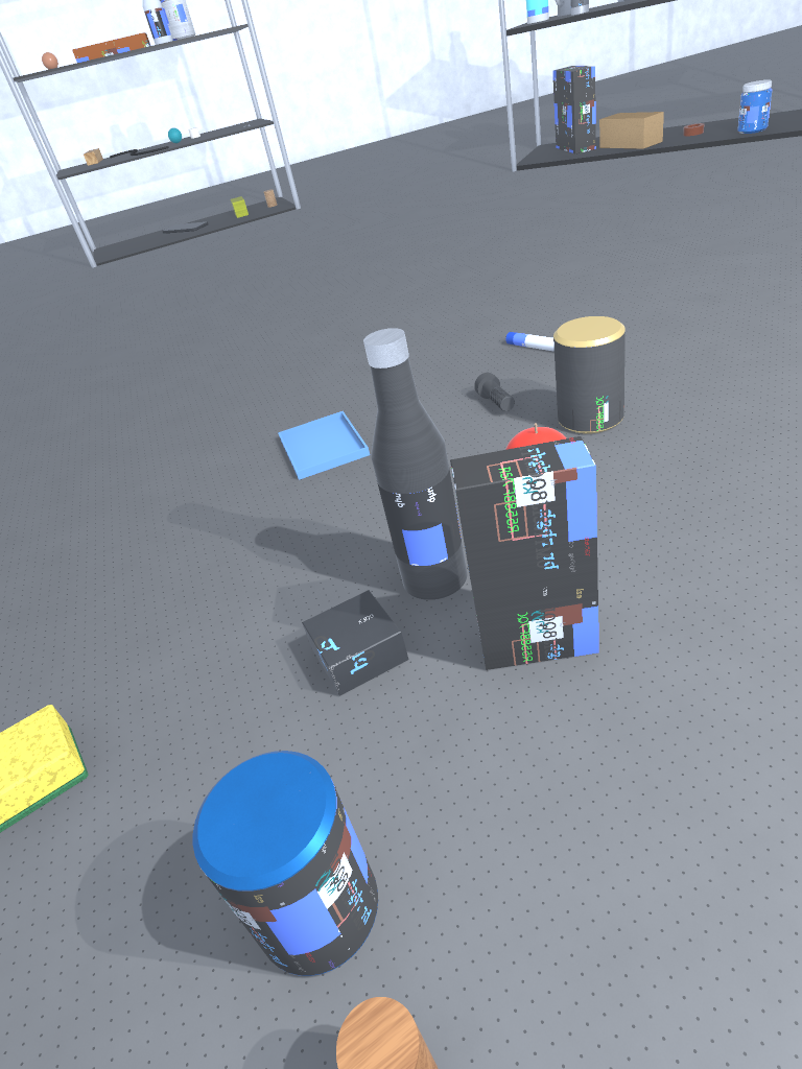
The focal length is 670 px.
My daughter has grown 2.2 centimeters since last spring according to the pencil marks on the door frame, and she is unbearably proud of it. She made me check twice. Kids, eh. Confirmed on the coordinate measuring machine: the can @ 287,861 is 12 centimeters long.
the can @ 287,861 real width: 7 centimeters
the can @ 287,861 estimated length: 12 centimeters
